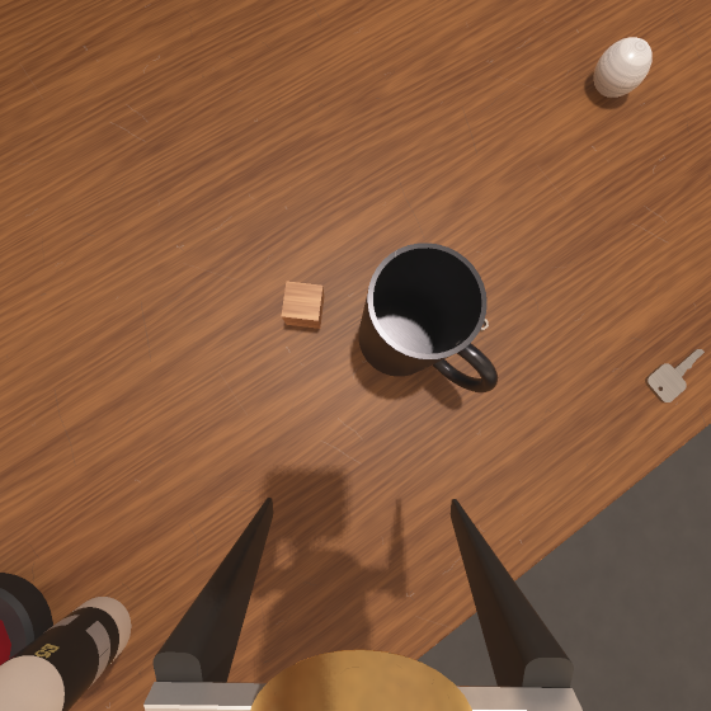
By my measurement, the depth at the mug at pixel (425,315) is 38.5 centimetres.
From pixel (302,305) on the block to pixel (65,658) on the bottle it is 31.8 centimetres.
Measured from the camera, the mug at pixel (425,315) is 38.5 centimetres away.
